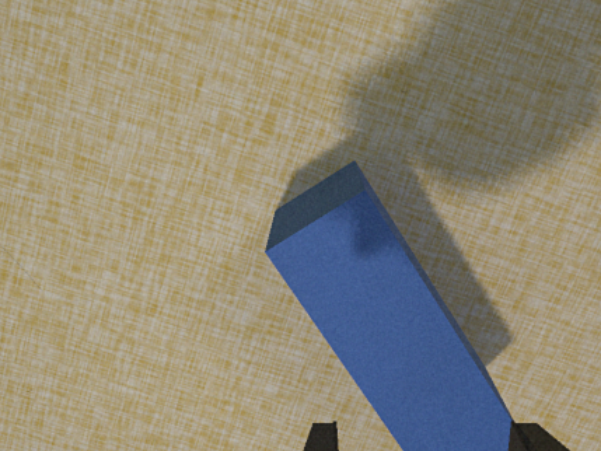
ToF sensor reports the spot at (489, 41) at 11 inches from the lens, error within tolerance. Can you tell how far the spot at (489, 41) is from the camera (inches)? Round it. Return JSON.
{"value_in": 11}

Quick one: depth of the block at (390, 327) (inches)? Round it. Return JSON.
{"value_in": 10}

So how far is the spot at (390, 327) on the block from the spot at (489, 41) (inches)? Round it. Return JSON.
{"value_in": 5}

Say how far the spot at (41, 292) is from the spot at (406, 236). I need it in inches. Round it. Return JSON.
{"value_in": 7}

